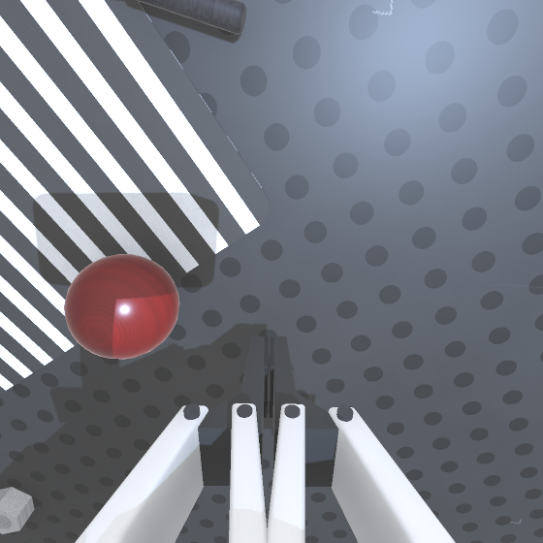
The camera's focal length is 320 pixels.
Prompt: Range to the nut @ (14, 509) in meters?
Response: ~0.211m

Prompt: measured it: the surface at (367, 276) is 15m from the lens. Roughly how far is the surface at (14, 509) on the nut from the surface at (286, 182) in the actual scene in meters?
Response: ~0.275m

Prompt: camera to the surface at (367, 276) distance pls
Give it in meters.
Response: 15m can't be right. It looks like about 0.146m.

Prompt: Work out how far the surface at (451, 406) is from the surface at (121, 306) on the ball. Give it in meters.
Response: ~0.174m

